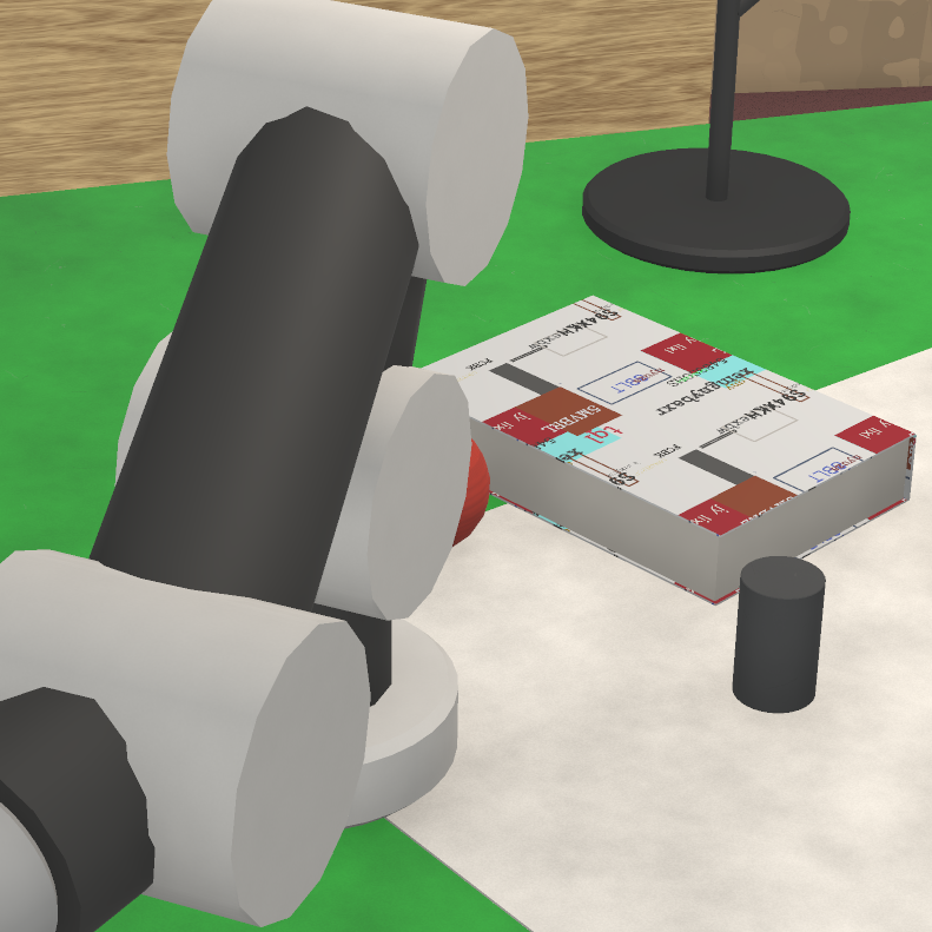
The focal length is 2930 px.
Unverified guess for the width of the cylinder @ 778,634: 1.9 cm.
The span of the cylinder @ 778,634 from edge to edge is 3.3 cm.
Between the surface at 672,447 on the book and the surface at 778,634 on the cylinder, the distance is 16.8 cm.
